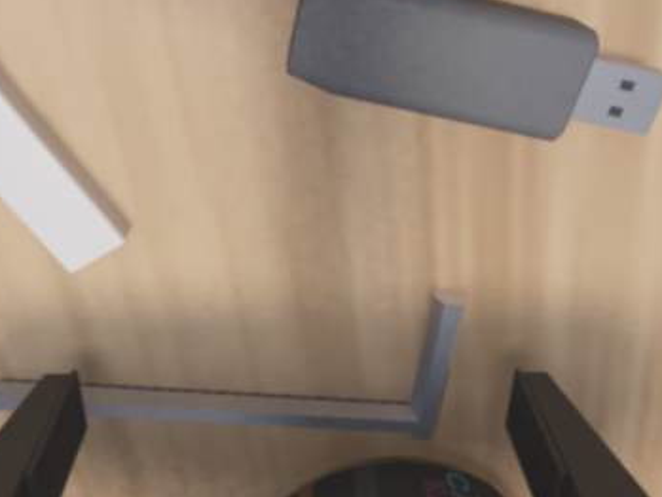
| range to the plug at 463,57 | 8.4 cm. |
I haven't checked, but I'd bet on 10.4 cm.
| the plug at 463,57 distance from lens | 8.4 cm. |
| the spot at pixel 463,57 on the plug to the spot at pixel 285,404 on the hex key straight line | 6.7 cm. |
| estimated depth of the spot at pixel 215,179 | 10.3 cm. |
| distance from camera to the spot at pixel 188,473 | 13.4 cm. |
